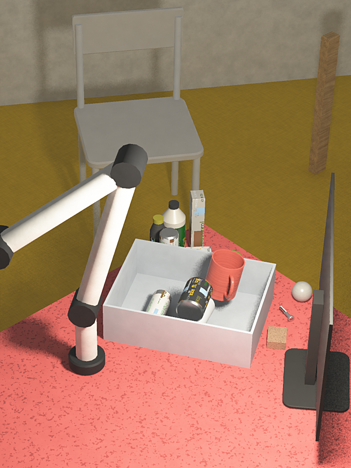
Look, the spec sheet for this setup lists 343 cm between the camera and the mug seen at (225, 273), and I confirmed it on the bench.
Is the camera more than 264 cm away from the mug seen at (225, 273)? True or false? true
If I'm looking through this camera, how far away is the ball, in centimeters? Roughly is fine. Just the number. 356
